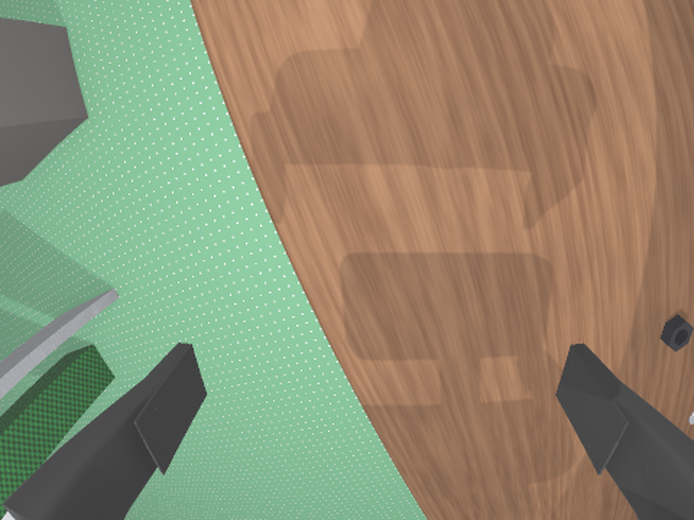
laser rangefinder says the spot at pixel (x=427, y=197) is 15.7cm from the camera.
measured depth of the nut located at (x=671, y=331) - 15.6cm
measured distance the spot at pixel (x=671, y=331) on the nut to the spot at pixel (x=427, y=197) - 17.1cm
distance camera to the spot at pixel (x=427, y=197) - 15.7cm
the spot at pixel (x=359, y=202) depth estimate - 16.1cm
